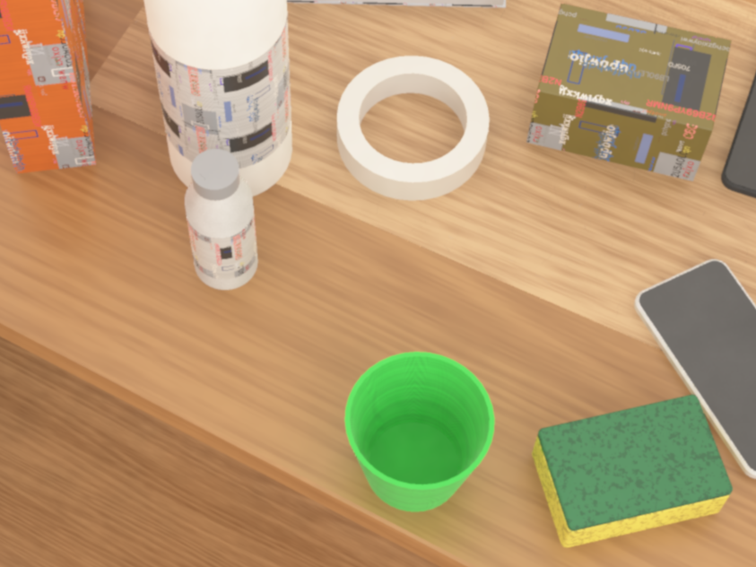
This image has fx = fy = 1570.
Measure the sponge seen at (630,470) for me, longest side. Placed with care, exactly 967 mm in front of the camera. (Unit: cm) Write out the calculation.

Depth ≈ 96.7 cm (given)
Edges: (544, 490), (717, 450)
Size in pixels = √((717 − 544)² + (490 − 450)²) = 178 px
Actual size = depth × size in pixels ÷ focal length = 96.7 × 178 ÷ 1570 = 11.0 cm
